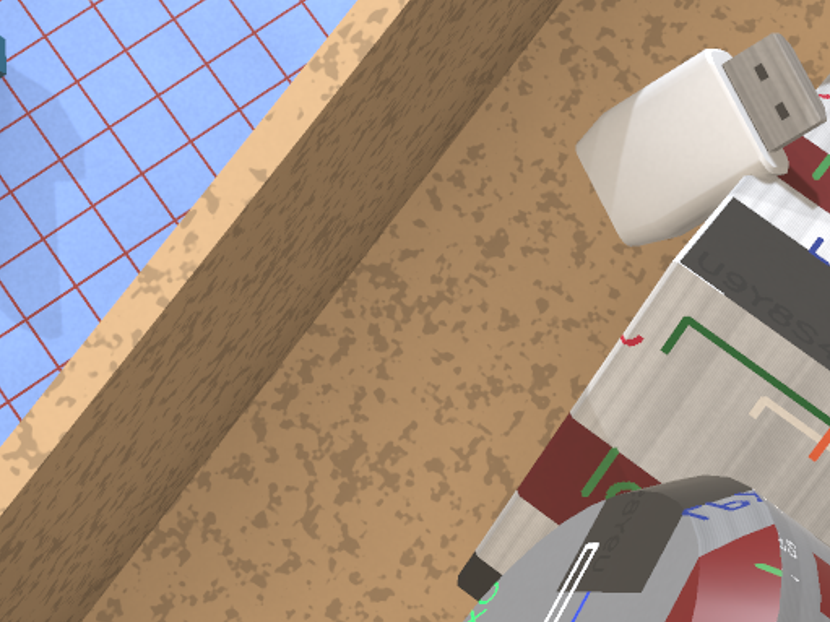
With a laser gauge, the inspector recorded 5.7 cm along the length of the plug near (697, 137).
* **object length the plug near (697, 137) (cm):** 5.7
